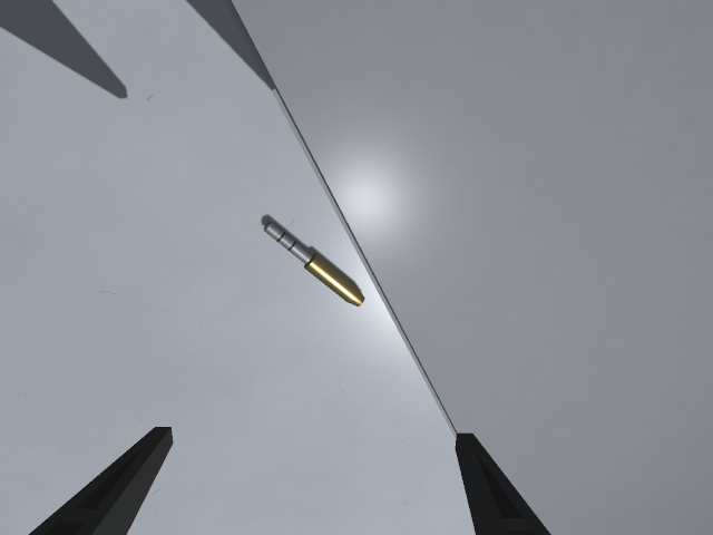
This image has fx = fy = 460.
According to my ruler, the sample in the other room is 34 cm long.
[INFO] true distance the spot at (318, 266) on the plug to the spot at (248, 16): 96 cm
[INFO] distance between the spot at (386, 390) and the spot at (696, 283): 147 cm
